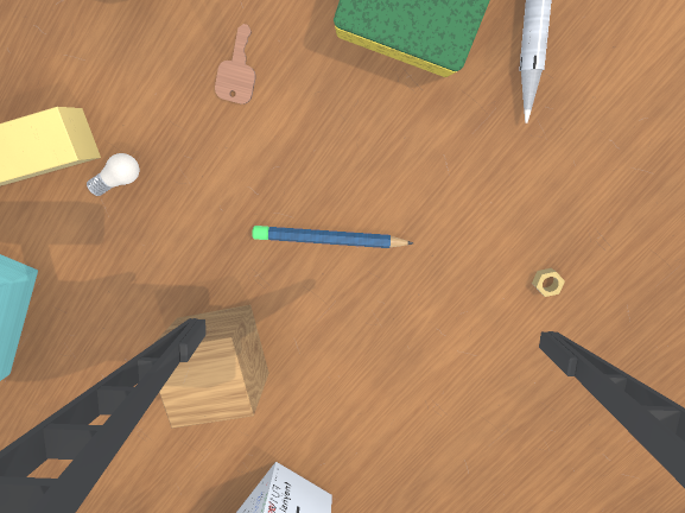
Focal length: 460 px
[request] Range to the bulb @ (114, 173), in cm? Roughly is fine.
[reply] roughly 29 cm
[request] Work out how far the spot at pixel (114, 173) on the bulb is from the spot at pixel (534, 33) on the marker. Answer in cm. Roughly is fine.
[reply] roughly 26 cm
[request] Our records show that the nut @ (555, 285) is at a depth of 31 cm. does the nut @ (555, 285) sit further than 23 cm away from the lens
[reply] yes
